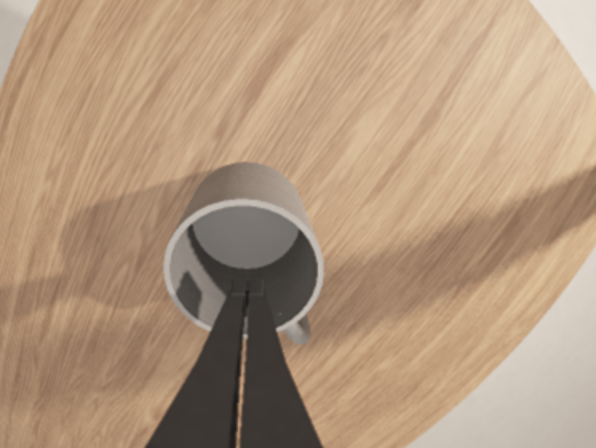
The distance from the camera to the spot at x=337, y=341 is 30.3 cm.
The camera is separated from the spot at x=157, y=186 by 23.4 cm.
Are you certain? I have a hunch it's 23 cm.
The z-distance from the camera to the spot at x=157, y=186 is 23.4 cm.
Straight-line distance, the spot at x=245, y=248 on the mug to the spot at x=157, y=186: 7.6 cm.
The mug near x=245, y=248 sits 25.5 cm from the camera.
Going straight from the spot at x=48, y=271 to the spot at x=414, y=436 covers 44 cm.
